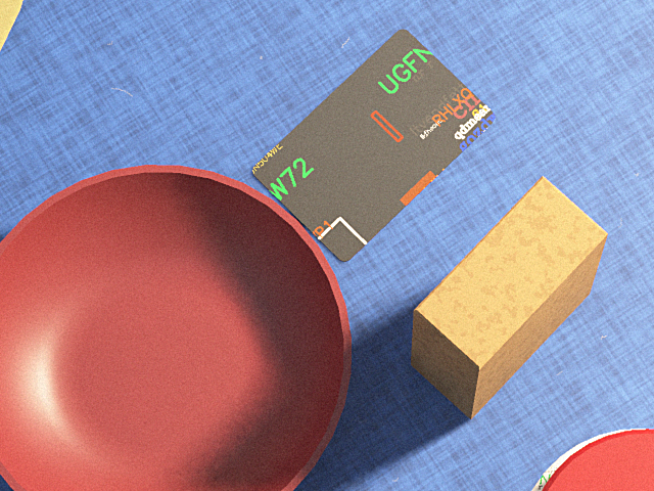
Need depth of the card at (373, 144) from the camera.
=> 116.2 centimeters
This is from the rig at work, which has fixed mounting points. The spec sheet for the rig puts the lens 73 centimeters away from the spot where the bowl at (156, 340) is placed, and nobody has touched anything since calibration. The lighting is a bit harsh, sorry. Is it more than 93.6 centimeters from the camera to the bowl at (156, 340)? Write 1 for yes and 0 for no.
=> 0
